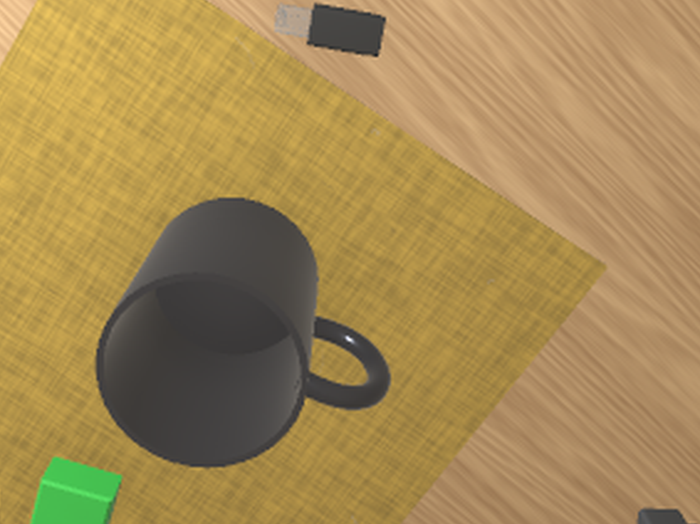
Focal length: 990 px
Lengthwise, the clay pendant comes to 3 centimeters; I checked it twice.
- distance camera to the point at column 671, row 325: 47.8 centimeters
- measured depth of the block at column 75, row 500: 48.3 centimeters
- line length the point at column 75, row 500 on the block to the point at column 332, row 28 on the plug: 26 centimeters
